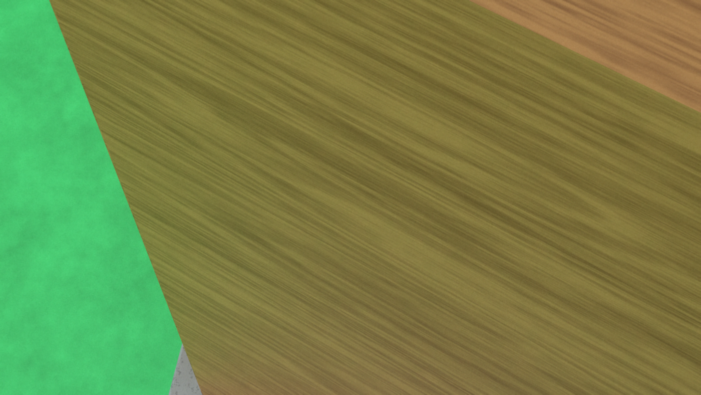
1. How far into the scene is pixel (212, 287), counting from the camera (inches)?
23.3
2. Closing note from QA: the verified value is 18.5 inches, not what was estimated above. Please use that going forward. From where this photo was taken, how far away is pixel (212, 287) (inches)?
18.5
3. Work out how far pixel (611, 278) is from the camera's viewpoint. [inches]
10.7
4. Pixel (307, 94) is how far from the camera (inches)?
11.1
